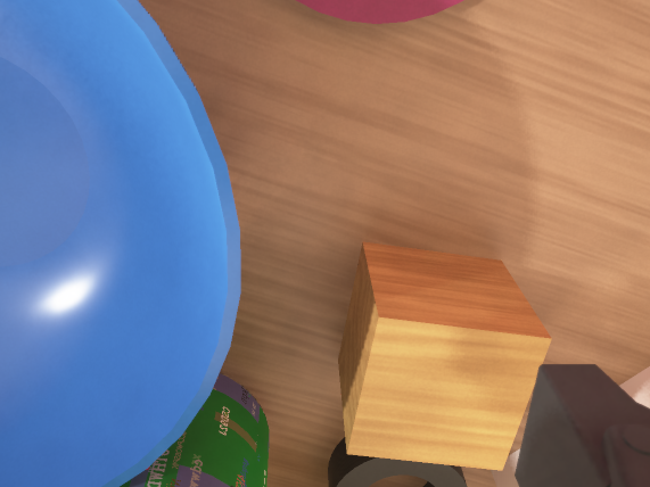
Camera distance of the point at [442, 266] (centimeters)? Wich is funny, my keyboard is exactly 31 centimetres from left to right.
Roughly 21 centimetres.
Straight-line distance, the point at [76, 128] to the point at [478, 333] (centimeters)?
Roughly 13 centimetres.
